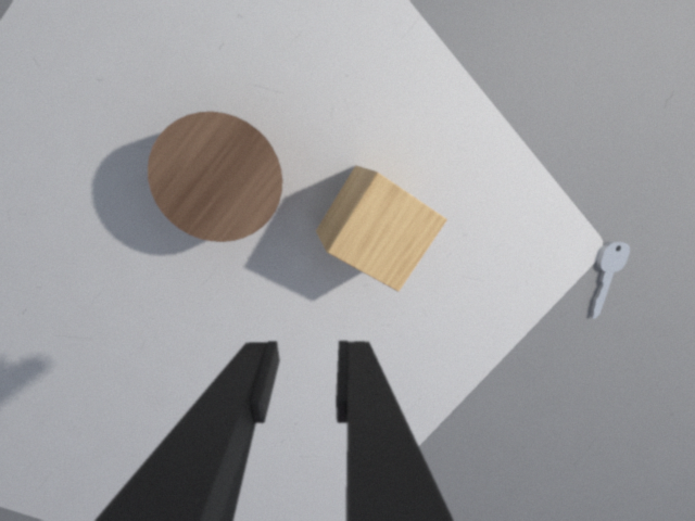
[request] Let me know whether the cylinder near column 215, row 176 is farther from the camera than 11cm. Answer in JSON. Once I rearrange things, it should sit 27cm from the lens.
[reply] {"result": true}
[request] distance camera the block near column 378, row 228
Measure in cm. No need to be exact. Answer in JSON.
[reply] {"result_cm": 15}
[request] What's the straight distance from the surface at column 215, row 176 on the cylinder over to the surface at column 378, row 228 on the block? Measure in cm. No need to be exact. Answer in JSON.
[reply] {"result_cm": 7}
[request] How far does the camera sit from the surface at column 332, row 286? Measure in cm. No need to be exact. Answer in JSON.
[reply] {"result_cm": 20}
